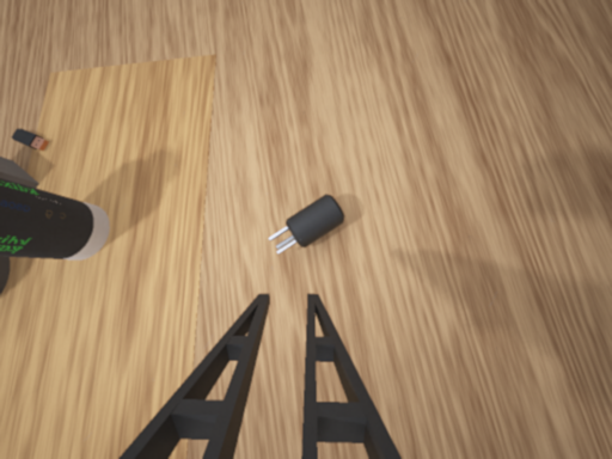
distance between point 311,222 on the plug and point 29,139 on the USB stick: 0.321 m
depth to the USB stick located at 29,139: 0.24 m
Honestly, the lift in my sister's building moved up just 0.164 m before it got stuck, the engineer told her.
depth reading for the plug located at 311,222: 0.168 m
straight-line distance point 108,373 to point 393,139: 0.326 m
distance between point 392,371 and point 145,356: 0.206 m
